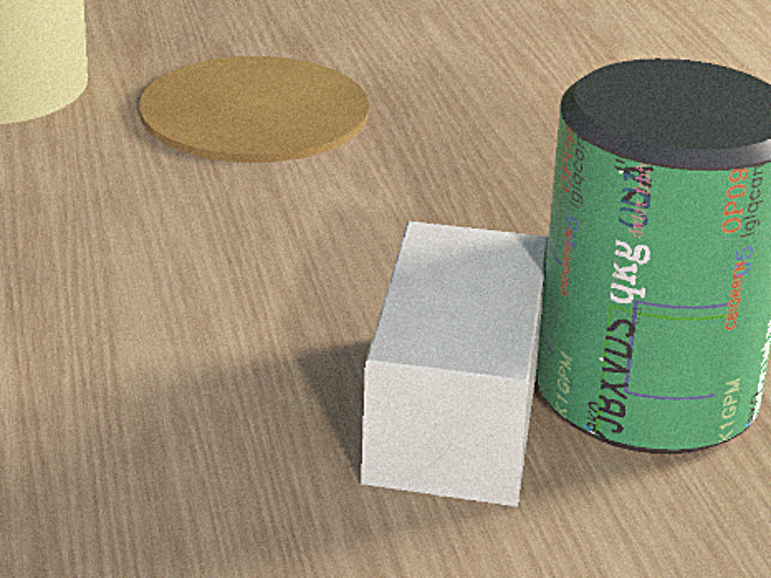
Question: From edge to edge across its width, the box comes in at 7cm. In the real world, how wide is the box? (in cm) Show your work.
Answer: Physical size ≈ 7.0 cm, as given
No estimate is needed, so the answer is 7.0 cm.
